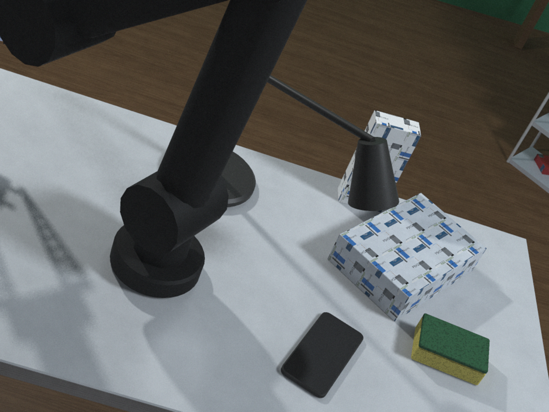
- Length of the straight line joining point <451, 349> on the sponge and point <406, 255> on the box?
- roughly 0.17 m
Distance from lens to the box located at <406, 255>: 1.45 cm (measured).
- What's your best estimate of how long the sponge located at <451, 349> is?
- roughly 0.12 m
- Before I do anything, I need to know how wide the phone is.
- roughly 0.07 m
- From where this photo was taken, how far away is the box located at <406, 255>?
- I think there's been a mix-up: it looks like 1.45 m, not 1.45 cm.
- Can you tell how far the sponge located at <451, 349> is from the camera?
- roughly 1.35 m
